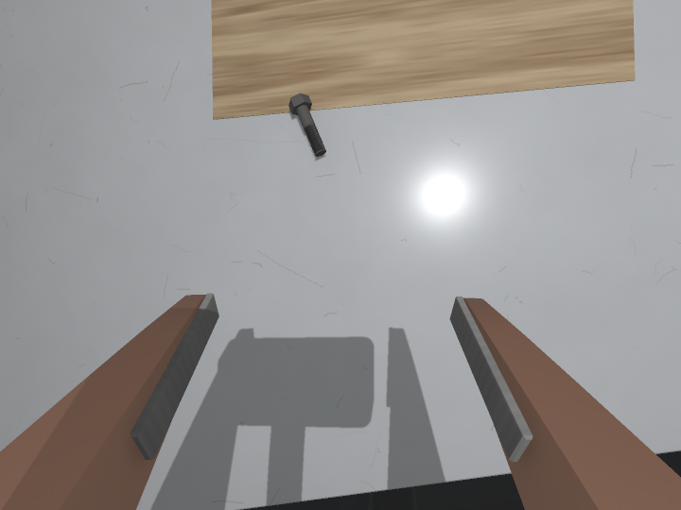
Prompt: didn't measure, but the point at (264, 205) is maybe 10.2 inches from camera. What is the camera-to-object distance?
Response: Roughly 8.4 inches.

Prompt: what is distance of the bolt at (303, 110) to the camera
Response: Around 7.8 inches.

